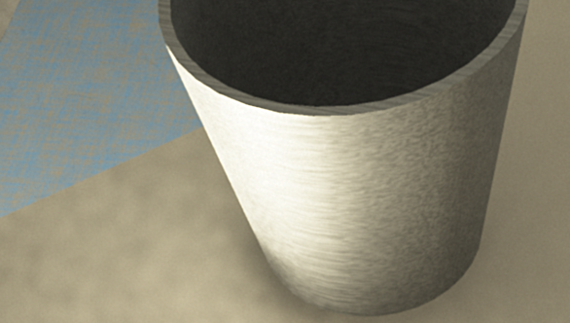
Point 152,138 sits 104.8cm from the camera.
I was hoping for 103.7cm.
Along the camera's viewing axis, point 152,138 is 104.8cm out.
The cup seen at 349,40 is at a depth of 38.7cm.
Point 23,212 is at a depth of 41.5cm.
